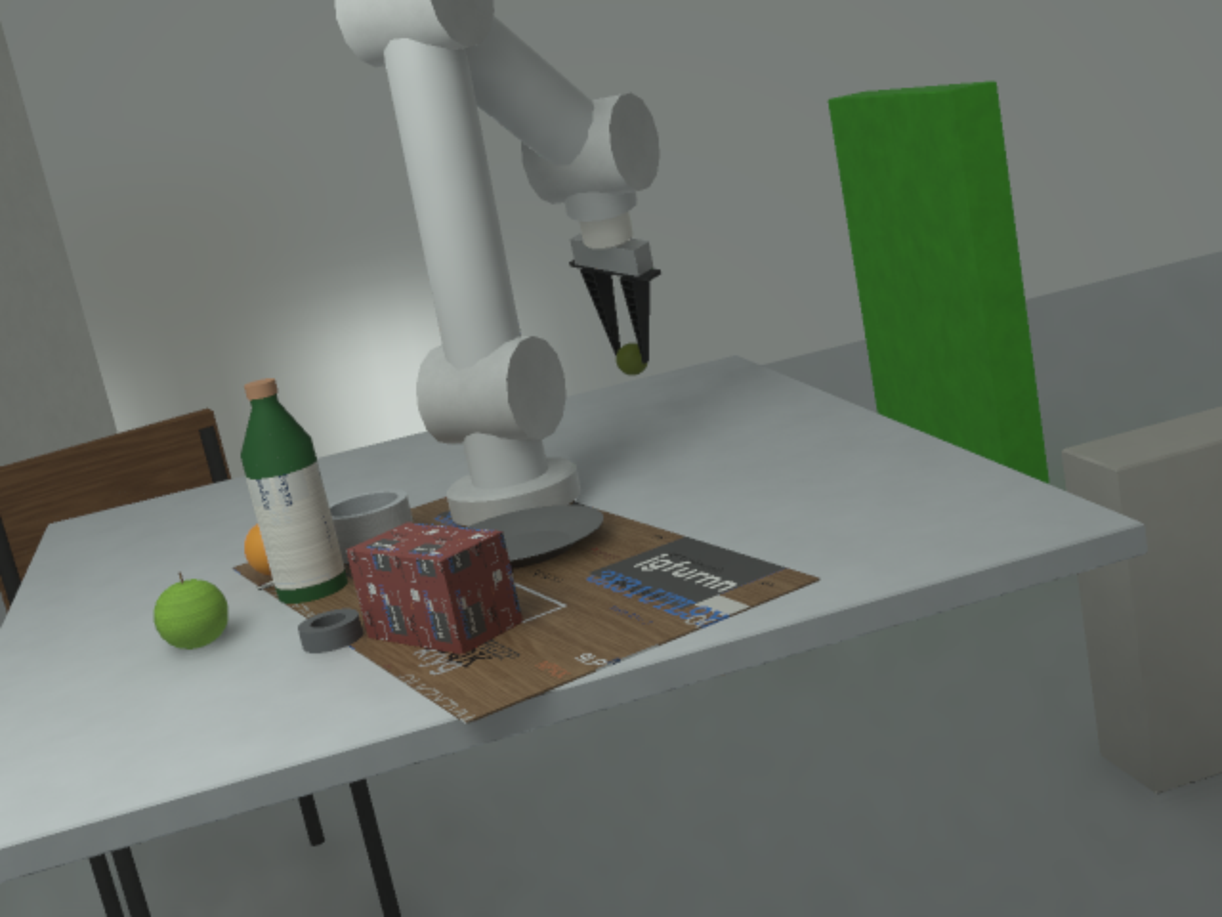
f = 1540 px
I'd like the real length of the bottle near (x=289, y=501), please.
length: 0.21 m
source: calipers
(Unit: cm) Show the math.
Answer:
Physical size ≈ 21.0 cm (as stated)
No estimate is needed, so the answer is 21.0 cm.
